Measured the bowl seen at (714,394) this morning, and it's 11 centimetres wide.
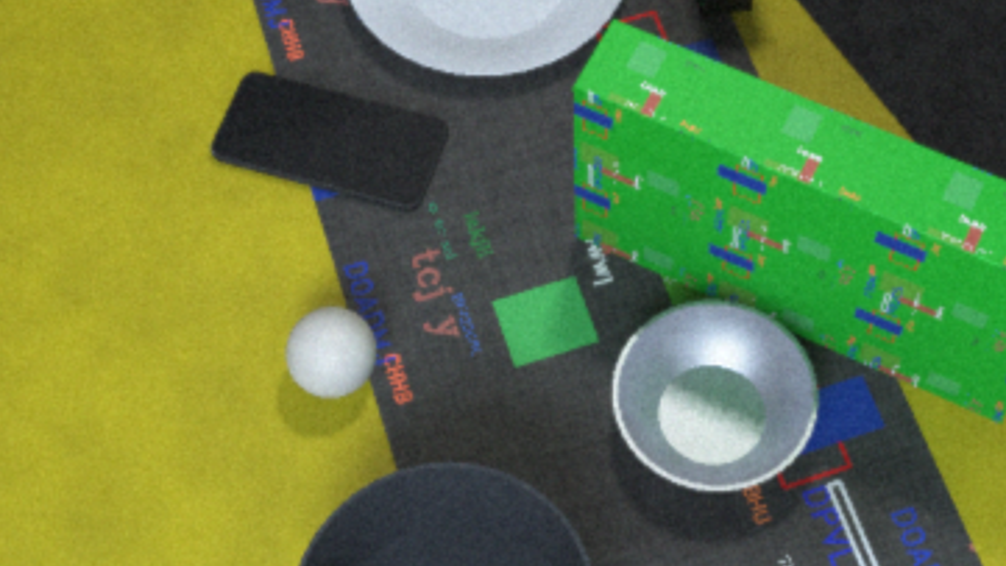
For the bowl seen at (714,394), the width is 11 centimetres.
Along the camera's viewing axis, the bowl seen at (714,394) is 108.5 centimetres out.
